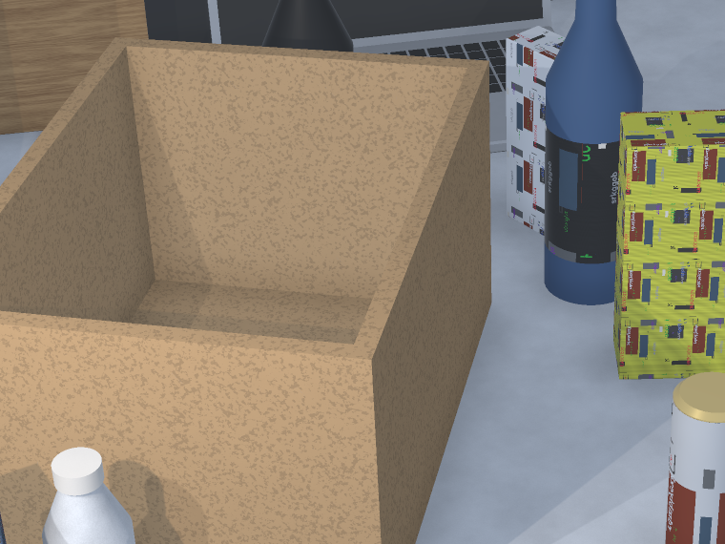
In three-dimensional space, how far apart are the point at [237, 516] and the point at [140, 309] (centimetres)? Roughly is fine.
~40 centimetres
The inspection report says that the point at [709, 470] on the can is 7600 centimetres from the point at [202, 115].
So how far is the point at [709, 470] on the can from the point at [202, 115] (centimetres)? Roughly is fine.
Roughly 52 centimetres. The 7600 centimetres figure must have the wrong number or unit.
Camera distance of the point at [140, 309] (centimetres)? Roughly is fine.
~157 centimetres
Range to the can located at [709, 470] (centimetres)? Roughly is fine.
~123 centimetres
